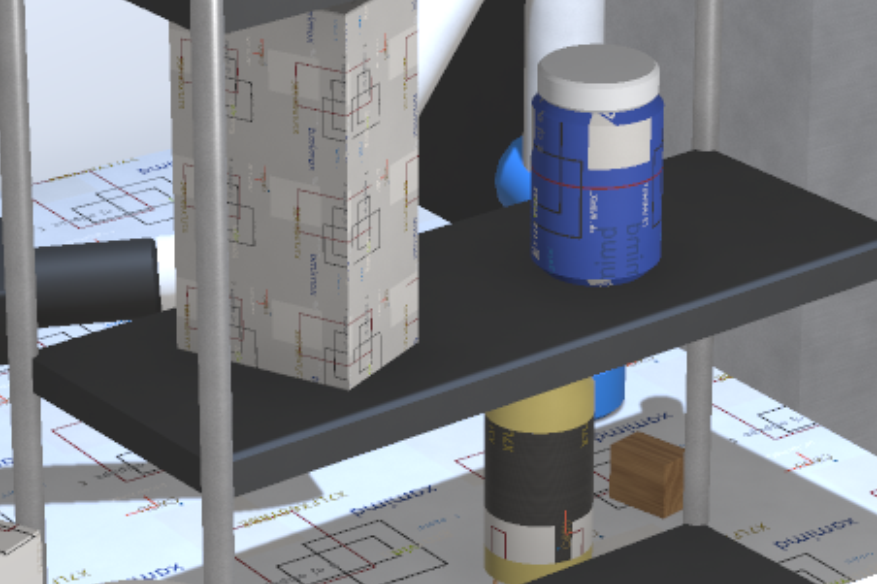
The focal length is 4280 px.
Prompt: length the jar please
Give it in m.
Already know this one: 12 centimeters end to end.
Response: 0.12 m

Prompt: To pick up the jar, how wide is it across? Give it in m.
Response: 0.06 m

